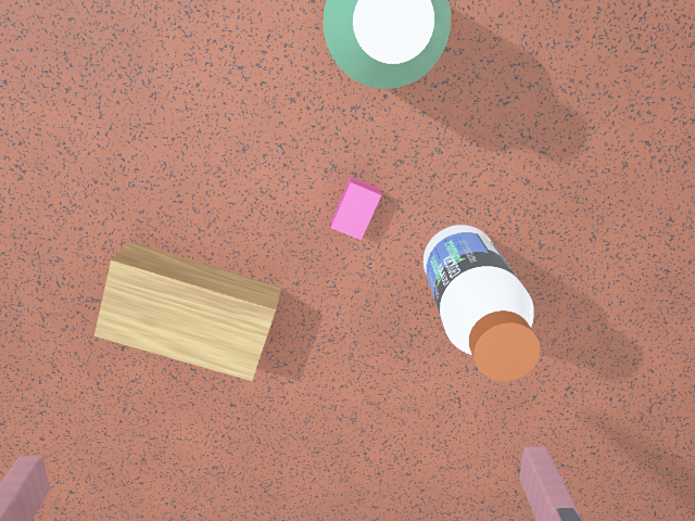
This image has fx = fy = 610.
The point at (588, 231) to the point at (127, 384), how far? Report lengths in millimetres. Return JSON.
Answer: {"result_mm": 323}
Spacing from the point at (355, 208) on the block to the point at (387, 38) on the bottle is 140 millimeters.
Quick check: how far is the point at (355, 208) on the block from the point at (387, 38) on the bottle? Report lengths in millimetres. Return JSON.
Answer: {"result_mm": 140}
